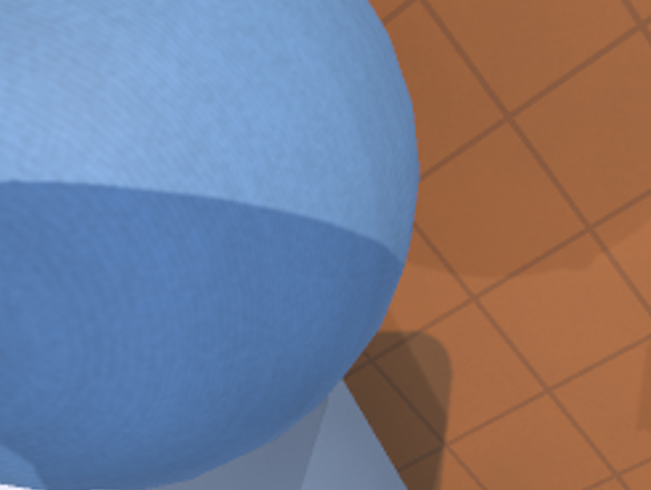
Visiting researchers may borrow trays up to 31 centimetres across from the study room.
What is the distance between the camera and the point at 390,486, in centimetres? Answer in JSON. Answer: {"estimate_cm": 14.6}
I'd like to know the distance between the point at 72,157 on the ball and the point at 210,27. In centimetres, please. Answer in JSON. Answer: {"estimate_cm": 1.4}
